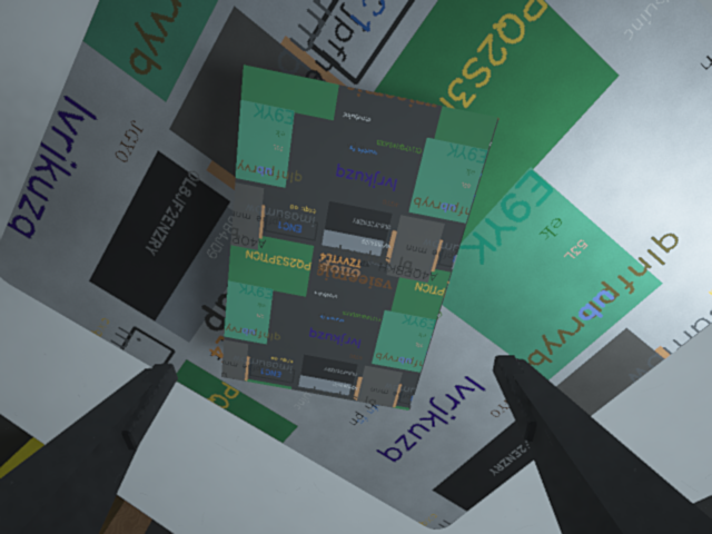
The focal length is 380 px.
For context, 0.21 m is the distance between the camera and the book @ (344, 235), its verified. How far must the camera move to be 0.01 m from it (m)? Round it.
0.2
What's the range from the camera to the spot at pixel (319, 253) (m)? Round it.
0.21
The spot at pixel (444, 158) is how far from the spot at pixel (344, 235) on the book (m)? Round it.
0.07
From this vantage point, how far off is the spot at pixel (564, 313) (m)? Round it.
0.26
